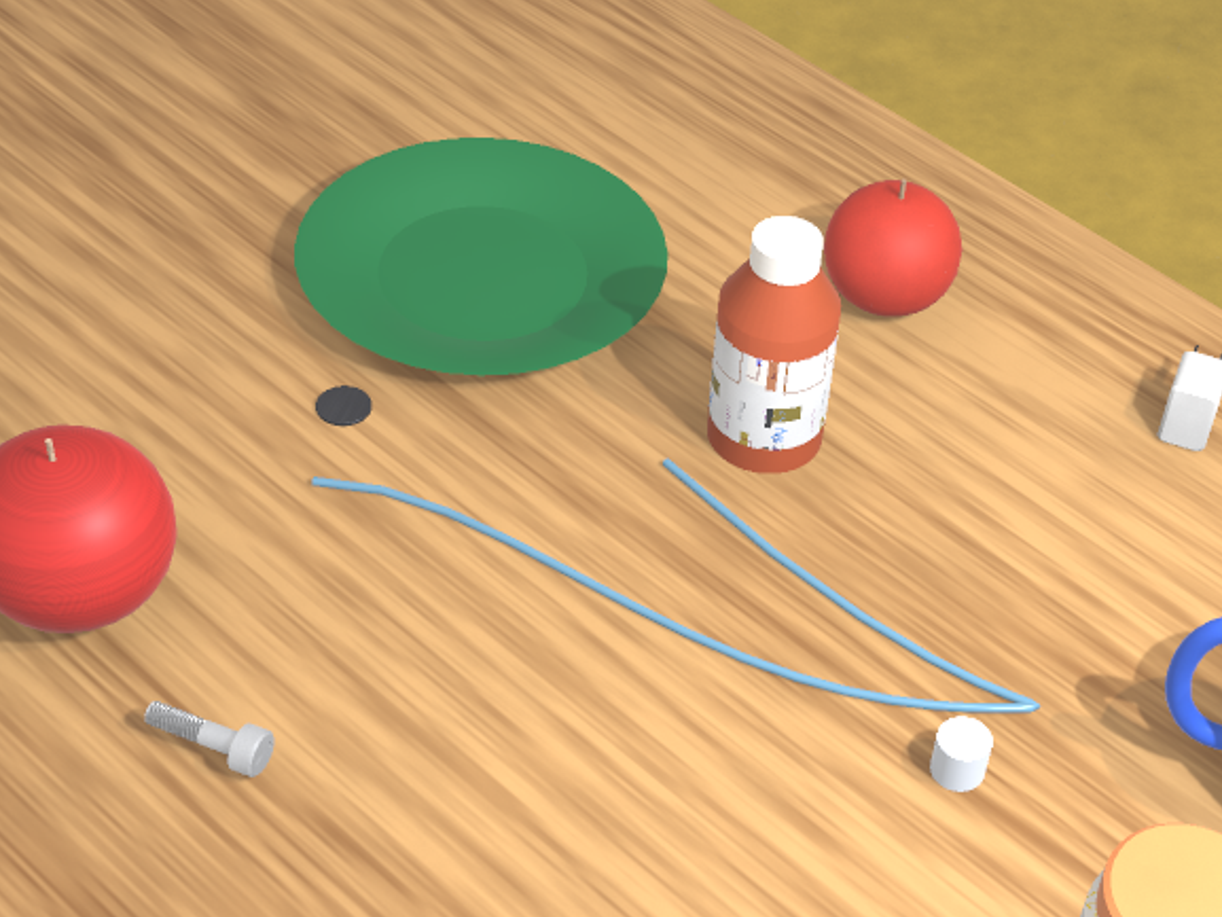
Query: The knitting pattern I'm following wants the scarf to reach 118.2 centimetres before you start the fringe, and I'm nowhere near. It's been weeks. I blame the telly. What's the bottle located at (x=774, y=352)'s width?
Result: 5.1 centimetres.
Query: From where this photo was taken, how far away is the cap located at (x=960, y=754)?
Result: 85.9 centimetres.
